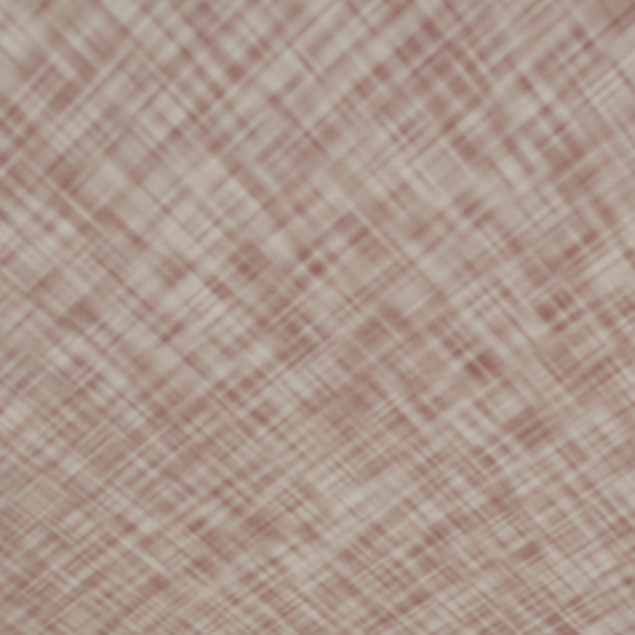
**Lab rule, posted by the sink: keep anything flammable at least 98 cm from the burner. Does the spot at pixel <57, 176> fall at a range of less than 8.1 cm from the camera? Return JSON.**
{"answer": false}

